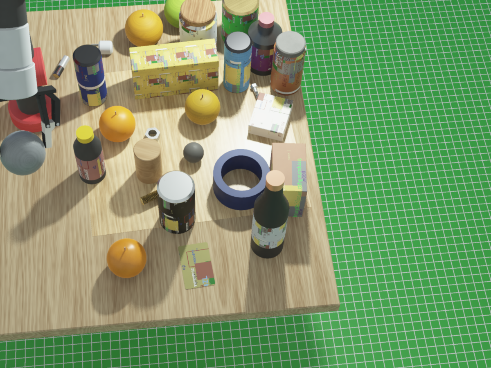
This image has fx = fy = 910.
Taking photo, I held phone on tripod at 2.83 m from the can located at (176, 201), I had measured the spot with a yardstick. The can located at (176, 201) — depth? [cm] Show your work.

Depth ≈ 283.0 cm (given)
There's nothing to calculate: the depth is 283.0 cm.
